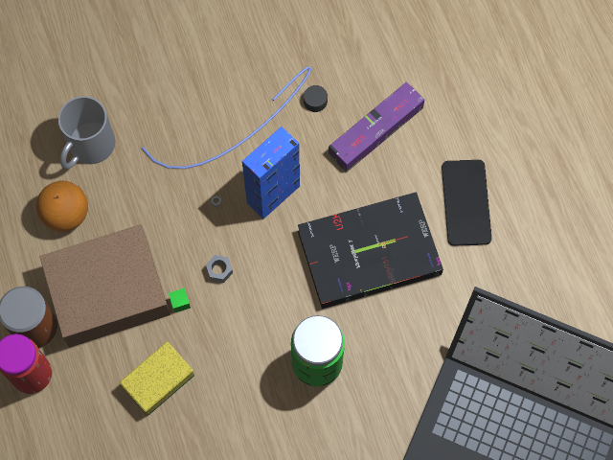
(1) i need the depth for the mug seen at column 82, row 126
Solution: around 2.22m
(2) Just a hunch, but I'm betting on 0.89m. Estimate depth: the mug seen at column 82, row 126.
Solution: around 2.22m
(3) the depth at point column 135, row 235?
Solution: around 2.09m
